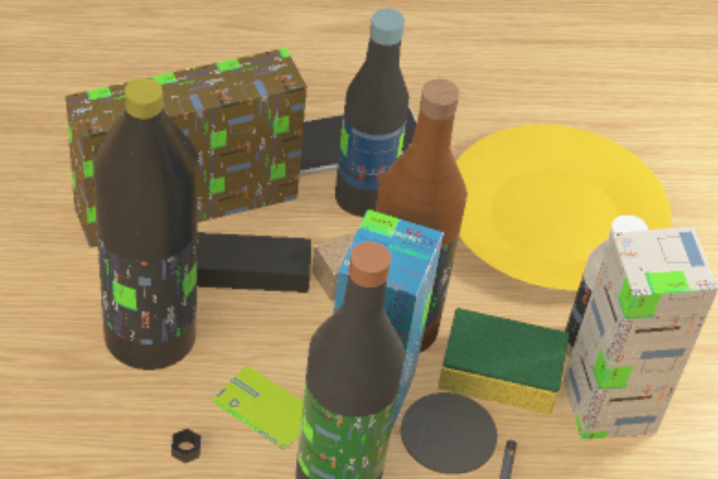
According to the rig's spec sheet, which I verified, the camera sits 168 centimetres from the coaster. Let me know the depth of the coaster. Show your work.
Depth ≈ 168.0 cm (as stated)
Answer: 168.0 cm
